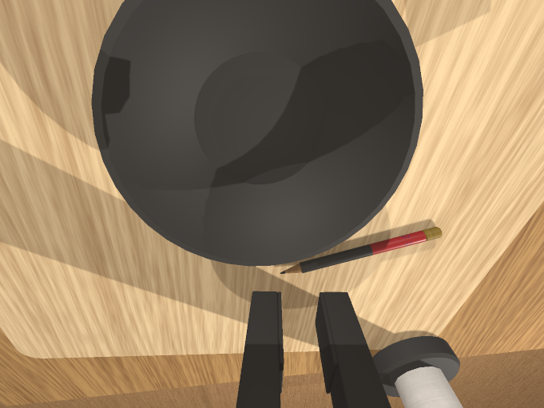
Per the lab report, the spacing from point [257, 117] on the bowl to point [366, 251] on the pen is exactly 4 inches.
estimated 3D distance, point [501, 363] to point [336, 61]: 99 inches
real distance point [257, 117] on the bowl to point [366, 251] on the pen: 4 inches
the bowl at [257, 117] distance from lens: 4 inches
